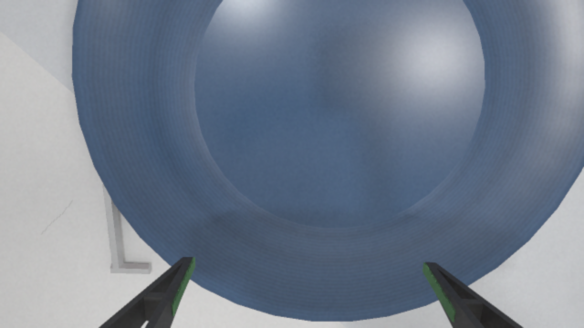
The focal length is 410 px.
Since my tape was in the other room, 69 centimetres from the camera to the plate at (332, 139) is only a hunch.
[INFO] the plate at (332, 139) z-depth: 23 centimetres
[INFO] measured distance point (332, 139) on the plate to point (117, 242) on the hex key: 14 centimetres
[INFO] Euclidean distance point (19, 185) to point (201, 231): 11 centimetres
